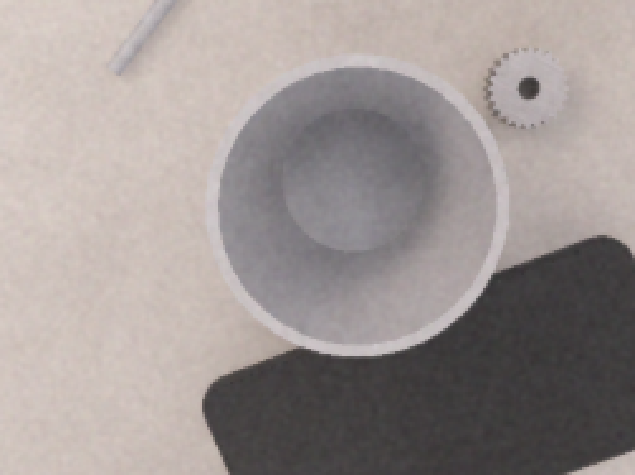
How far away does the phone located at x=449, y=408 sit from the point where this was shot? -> 0.35 m
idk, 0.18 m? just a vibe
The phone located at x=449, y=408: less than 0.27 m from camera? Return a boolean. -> False
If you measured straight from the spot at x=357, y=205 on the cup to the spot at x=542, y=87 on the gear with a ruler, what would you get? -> 0.07 m
